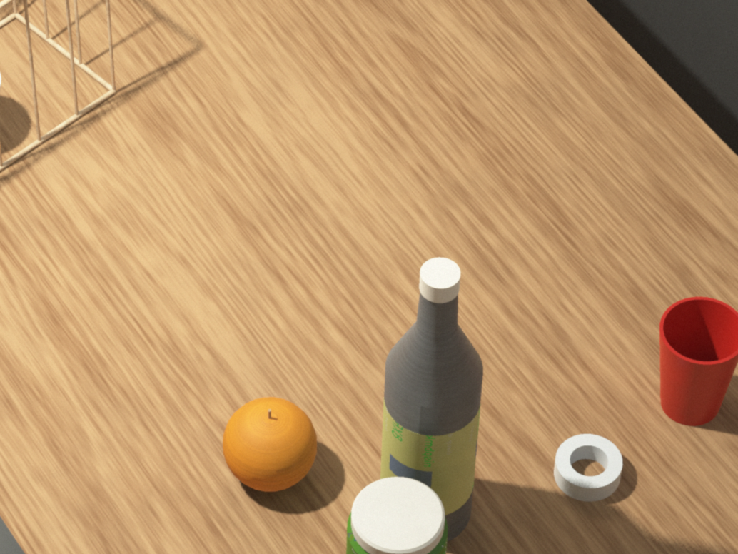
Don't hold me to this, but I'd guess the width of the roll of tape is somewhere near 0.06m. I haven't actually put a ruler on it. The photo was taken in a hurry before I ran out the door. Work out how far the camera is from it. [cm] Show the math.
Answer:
Actual size ≈ 5.5 cm
Endpoints: (554, 463), (621, 471)
Size in pixels = √((621 − 554)² + (471 − 463)²) = 67 px
Focal length ≈ 2770 px
Distance from the camera = focal length × actual size ÷ size in pixels = 2770 × 5.5 ÷ 67 = 227.4 cm
